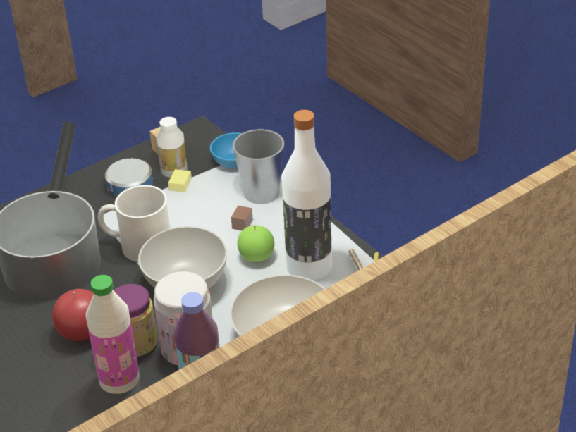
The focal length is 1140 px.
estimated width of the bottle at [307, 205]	0.07 meters
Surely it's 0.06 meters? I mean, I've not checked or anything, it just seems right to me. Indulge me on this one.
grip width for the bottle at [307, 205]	0.07 meters
